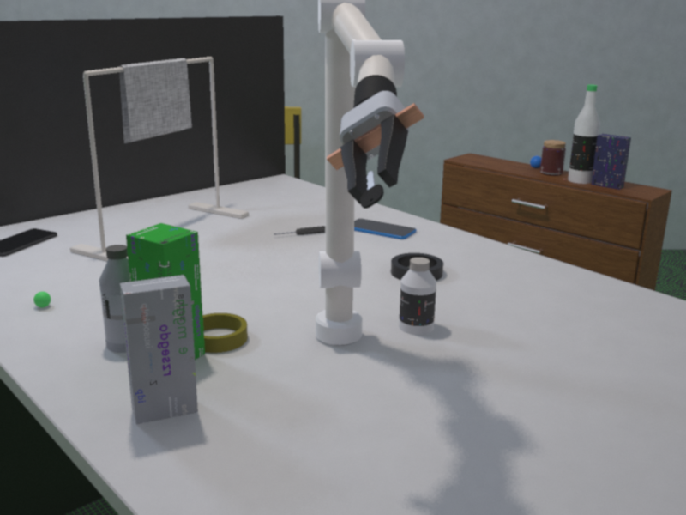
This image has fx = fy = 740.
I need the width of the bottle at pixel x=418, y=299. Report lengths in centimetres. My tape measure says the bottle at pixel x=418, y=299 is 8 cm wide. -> 8 cm
